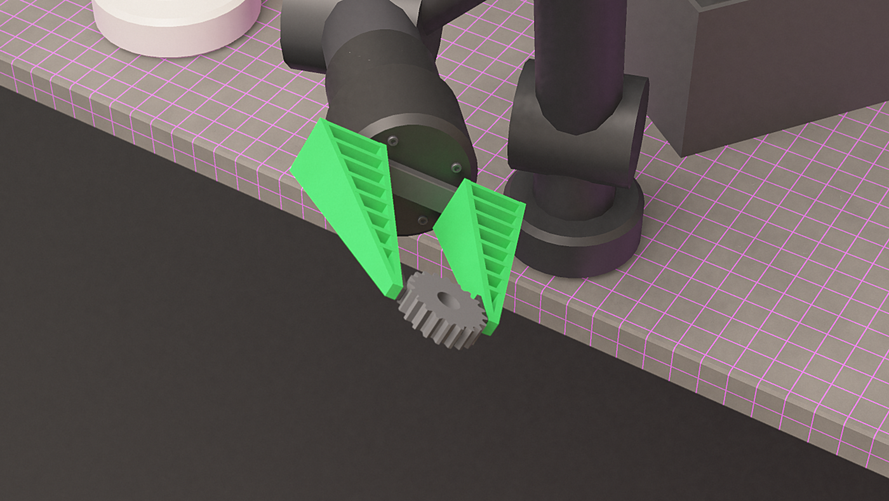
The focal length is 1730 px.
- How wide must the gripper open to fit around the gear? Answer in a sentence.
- I'd say 3.6 centimetres.
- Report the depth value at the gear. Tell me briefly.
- 70.8 centimetres, roughly.
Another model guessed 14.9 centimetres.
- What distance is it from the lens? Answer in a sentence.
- It's about 70.8 centimetres away.
